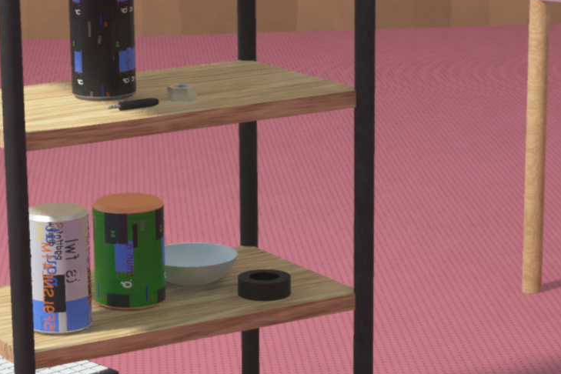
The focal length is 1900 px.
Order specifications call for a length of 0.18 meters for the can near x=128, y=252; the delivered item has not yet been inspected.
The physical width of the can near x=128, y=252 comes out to 0.07 meters.
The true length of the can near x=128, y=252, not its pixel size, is 0.12 meters.
